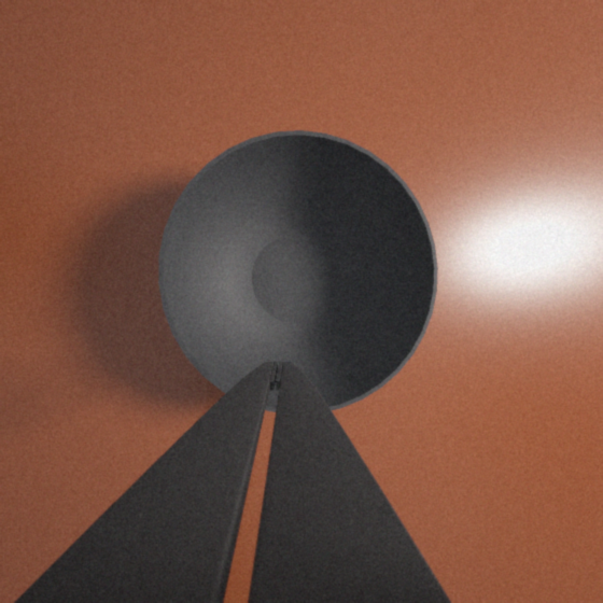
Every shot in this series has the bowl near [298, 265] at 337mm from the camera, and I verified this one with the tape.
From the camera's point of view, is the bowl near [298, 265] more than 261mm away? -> Yes.
